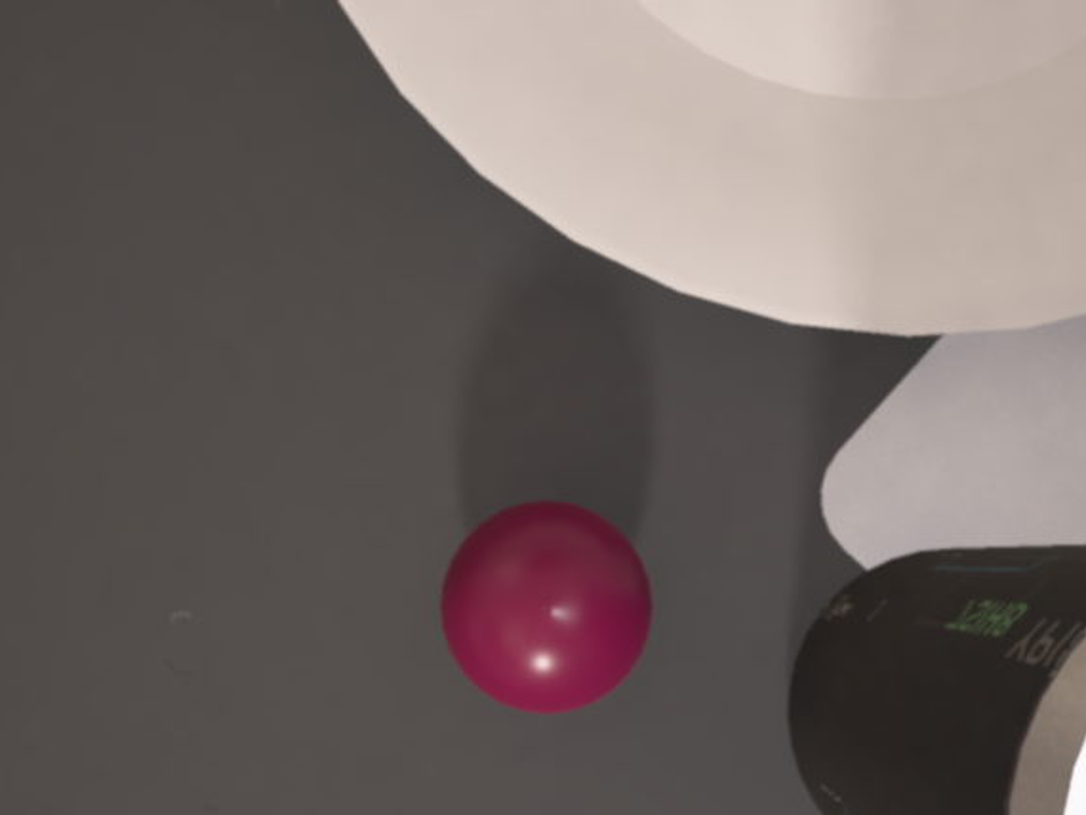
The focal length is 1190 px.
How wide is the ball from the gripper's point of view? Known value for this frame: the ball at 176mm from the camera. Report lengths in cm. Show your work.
Distance ≈ 17.6 cm (as stated)
Endpoints: (441, 607), (650, 607)
Apparent size = 650 − 441 = 209 px
Real size = distance × apparent size ÷ focal length = 17.6 × 209 ÷ 1190 = 3.1 cm
